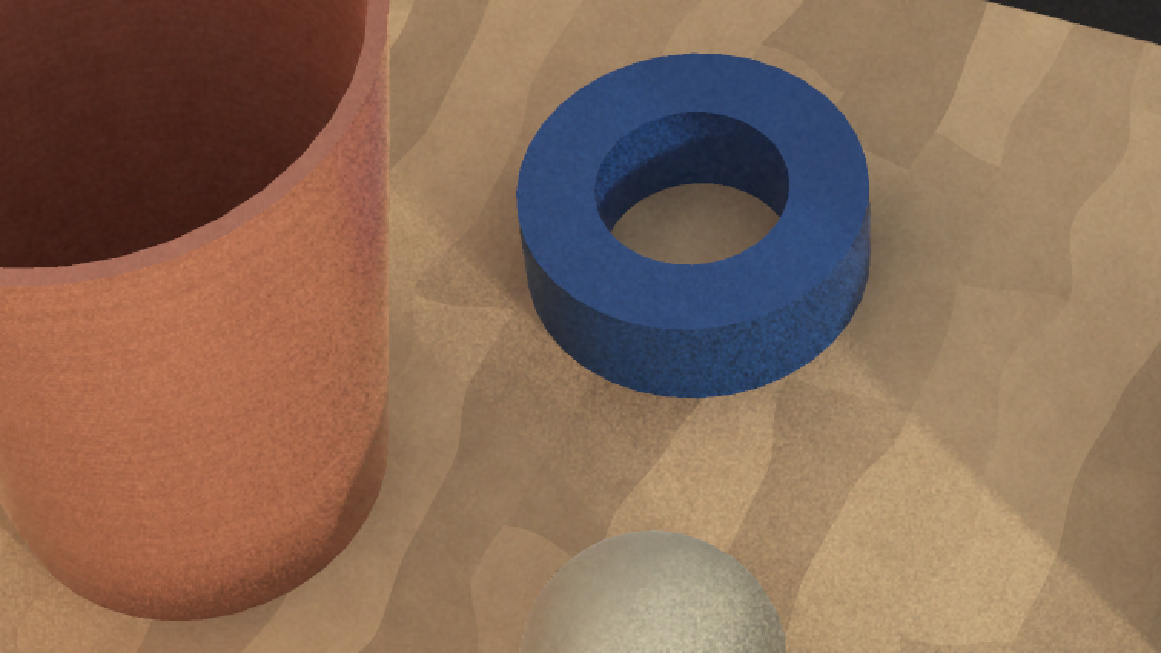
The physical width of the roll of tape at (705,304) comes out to 5.6 centimeters.
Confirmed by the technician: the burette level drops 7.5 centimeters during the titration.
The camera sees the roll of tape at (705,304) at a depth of 54.3 centimeters.
